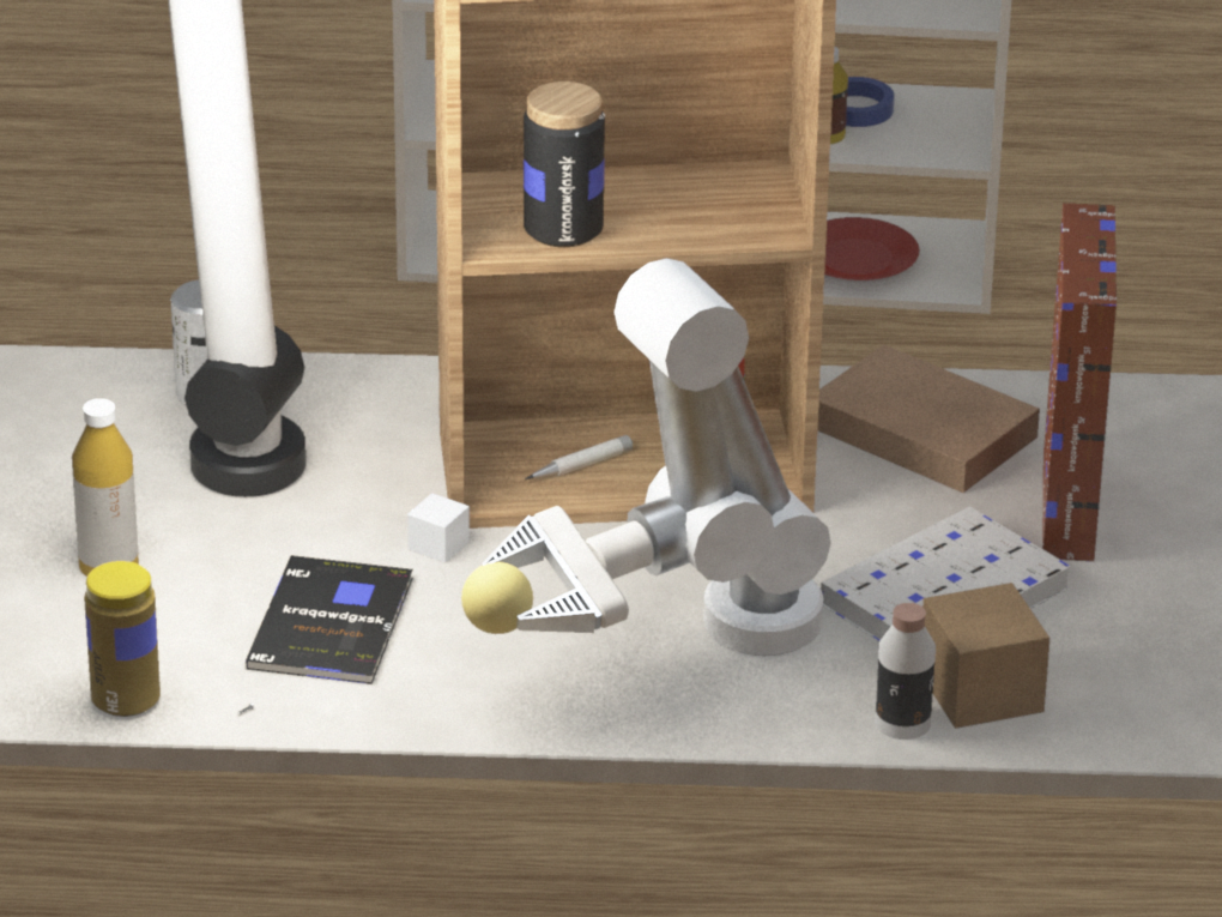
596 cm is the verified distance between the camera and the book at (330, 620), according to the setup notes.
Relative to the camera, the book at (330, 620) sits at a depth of 596 cm.
